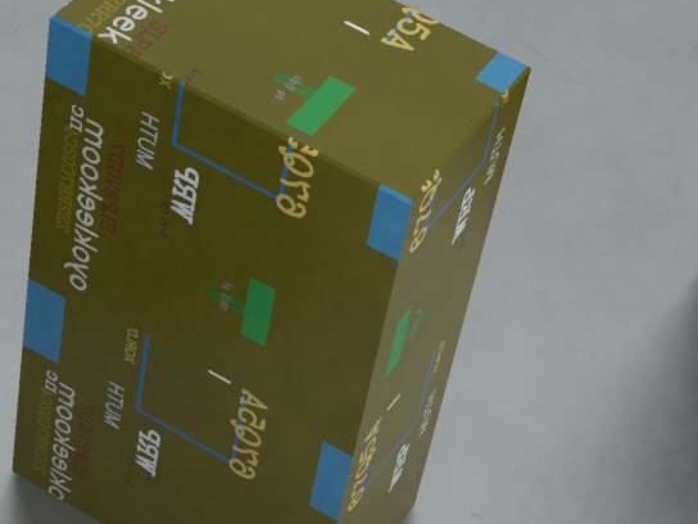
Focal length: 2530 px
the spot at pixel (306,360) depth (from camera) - 60 centimetres
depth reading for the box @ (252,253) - 59 centimetres
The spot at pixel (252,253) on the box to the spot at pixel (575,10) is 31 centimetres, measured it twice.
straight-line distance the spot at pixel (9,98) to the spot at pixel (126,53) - 23 centimetres
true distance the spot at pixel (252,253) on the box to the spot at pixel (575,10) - 31 centimetres
